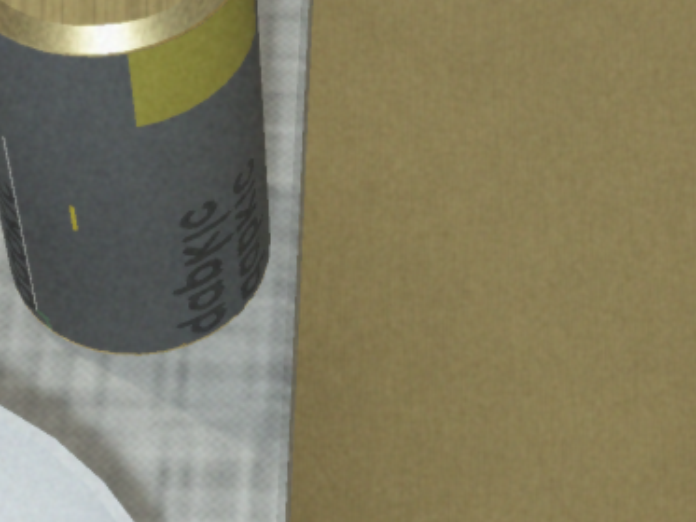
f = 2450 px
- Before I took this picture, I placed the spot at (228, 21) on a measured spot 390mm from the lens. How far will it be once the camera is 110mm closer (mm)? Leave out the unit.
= 280
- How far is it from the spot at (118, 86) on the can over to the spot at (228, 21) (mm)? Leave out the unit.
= 21
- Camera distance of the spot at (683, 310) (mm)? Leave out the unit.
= 1175
